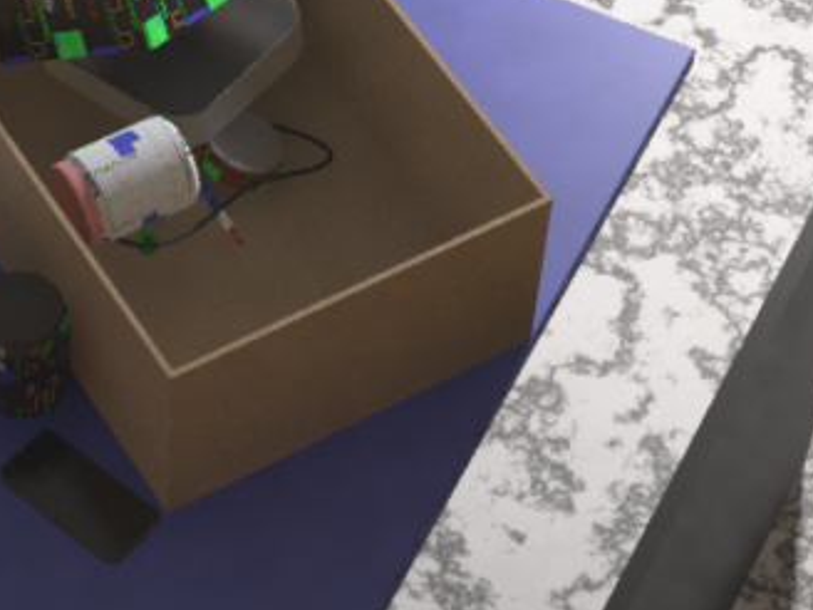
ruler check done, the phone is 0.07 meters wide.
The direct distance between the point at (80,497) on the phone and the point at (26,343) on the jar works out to 0.16 meters.
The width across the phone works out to 0.07 meters.
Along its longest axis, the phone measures 0.14 meters.
